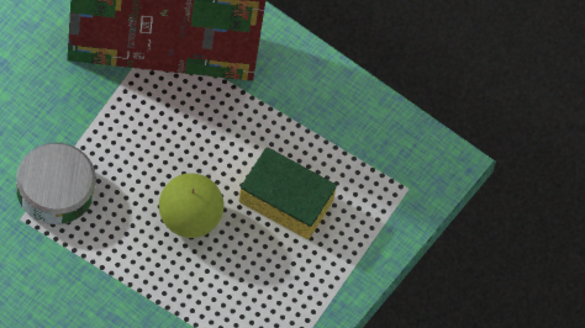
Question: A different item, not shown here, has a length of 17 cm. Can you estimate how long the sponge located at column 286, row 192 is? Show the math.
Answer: Depth ≈ 403.6 cm
Edges: (249, 172), (325, 214)
Size in the image = sqrt((325 - 249)^2 + (214 - 172)^2) = 87 px
Focal length ≈ 3790 px
Actual size = depth * size in the image / focal length = 403.6 * 87 / 3790 = 9.3 cm
